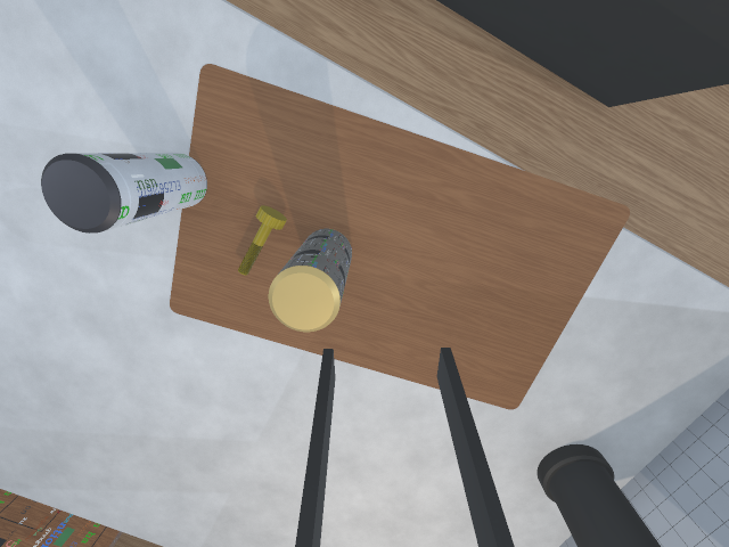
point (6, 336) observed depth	17 in
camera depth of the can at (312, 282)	10 in
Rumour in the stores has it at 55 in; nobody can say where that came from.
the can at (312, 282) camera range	10 in
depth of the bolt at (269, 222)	13 in
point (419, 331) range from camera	16 in
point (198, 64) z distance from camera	13 in
